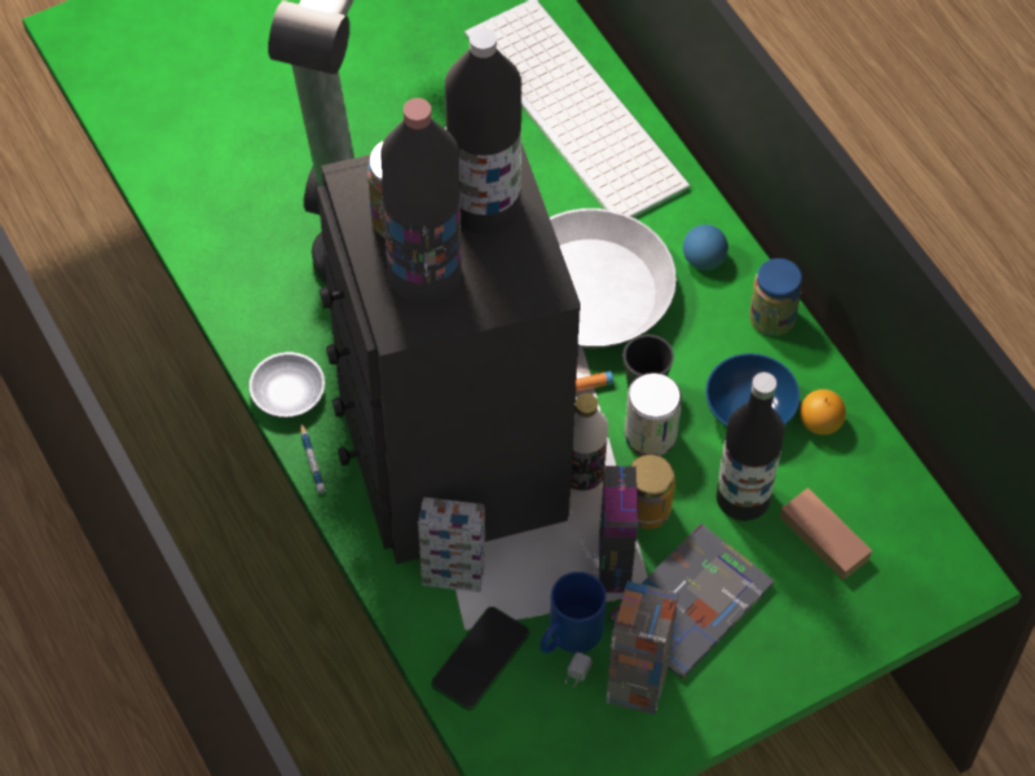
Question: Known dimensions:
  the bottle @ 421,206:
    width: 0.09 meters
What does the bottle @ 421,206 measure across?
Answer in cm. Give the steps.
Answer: True size ≈ 9.0 cm (your figure)
There's nothing to calculate: the width is 9.0 cm.
